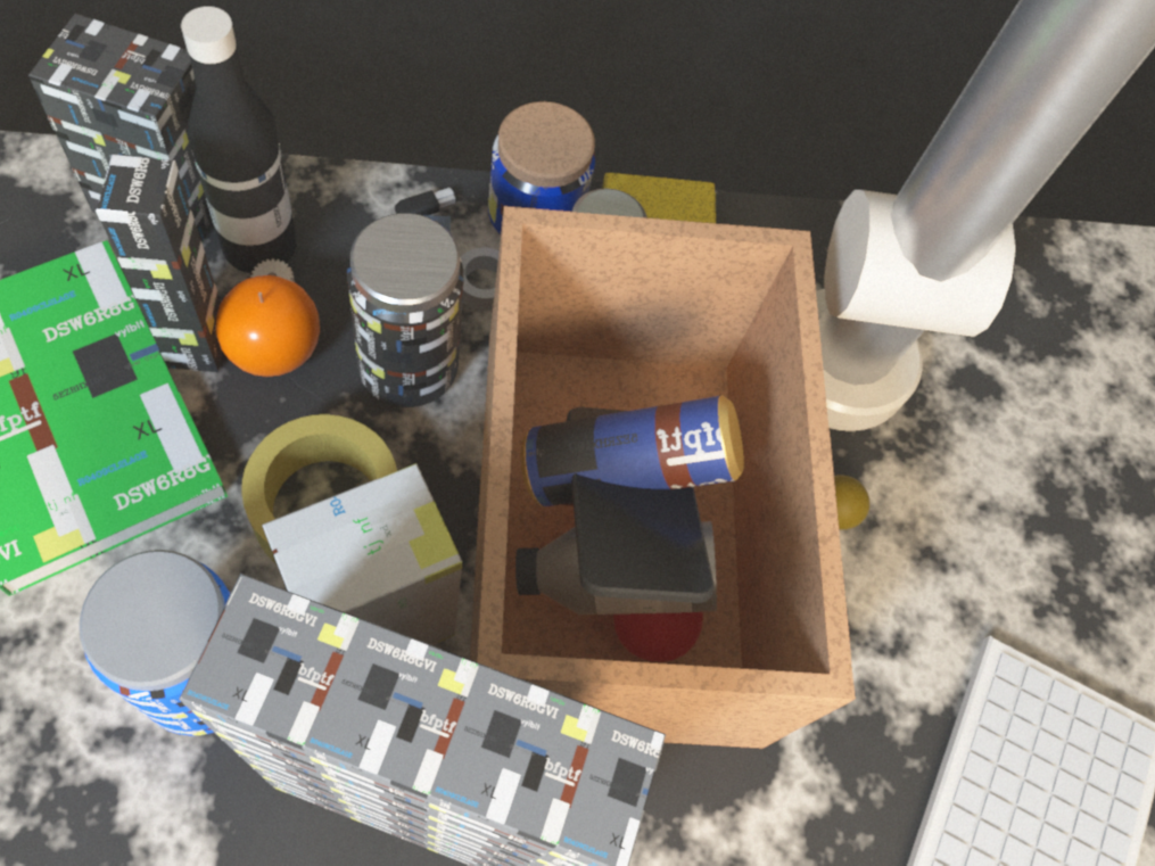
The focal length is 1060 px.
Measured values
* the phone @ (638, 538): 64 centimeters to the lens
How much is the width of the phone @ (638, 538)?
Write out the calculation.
Distance from the camera ≈ 64.0 cm, as given
Edge pixels: (576, 534), (704, 543)
Apparent span = √((704 - 576)² + (543 - 534)²) = 128 px
Actual span = distance from the camera · apparent span / focal length = 64.0 · 128 / 1060 = 7.7 cm
